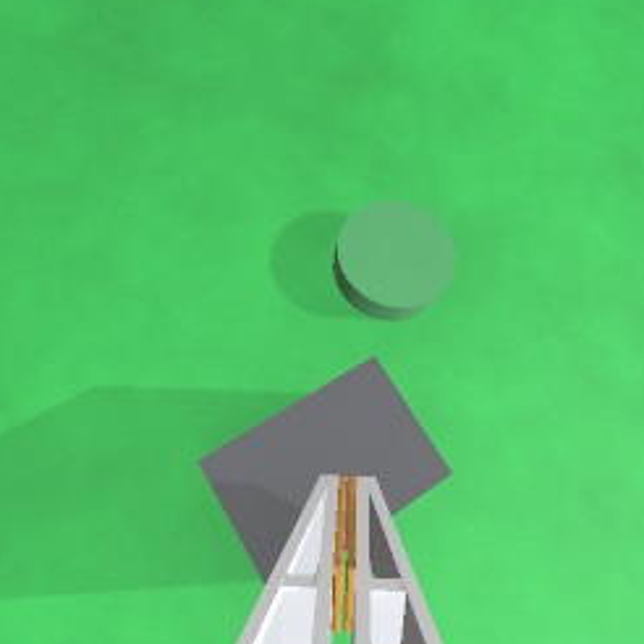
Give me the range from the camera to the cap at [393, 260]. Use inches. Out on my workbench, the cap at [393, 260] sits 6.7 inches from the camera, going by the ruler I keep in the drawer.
That's 6.7 inches.

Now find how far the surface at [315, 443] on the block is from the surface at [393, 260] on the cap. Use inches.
2.9 inches

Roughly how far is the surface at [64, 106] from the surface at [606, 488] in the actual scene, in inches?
I get 8.8 inches.

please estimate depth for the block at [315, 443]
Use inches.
Depth: 4.7 inches.

